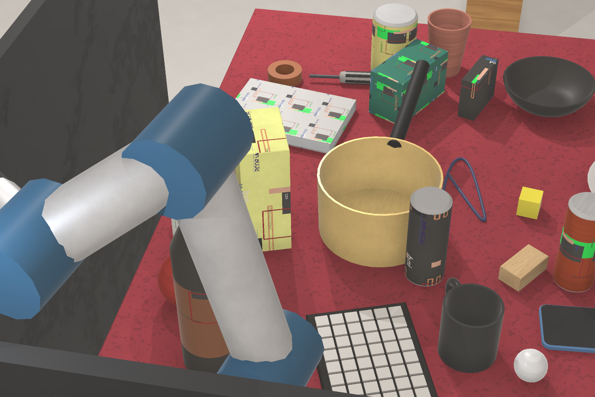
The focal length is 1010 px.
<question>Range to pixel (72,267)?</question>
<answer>87.6 centimetres</answer>
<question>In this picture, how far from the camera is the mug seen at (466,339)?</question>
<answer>118.8 centimetres</answer>
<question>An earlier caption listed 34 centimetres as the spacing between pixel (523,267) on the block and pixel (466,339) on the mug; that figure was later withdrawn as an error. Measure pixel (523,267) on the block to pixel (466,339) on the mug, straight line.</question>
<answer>18.6 centimetres</answer>
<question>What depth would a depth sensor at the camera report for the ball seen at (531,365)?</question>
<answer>118.8 centimetres</answer>
